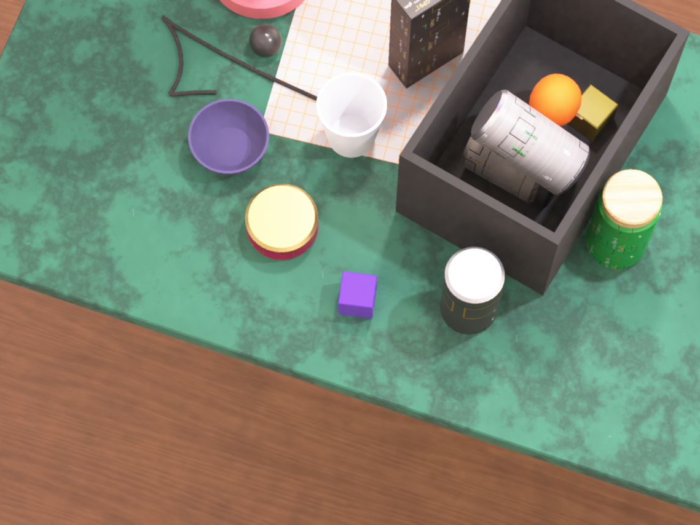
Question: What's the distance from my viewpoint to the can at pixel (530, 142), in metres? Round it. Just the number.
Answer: 2.1

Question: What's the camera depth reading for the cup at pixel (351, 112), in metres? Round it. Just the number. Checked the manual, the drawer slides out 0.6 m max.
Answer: 2.3

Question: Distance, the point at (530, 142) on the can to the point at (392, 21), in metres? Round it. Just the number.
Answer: 0.2

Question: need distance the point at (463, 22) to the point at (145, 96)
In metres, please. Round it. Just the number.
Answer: 0.4

